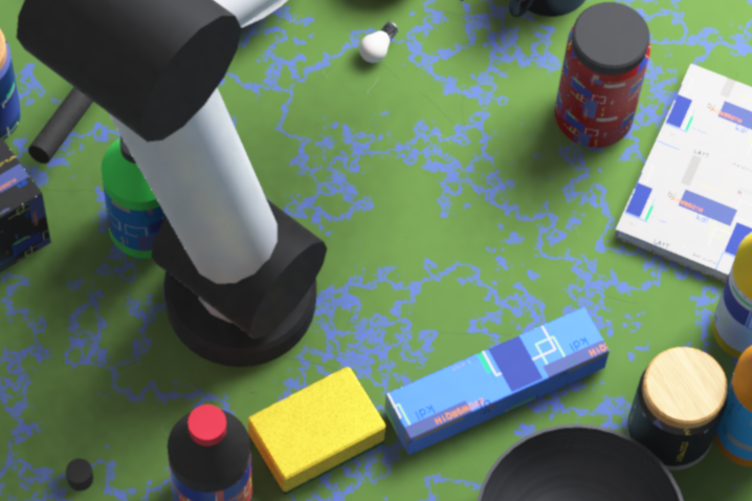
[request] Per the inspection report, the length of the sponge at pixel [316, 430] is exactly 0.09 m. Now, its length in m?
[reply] 0.09 m.
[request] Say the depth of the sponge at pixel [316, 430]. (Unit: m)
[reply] 1.89 m.
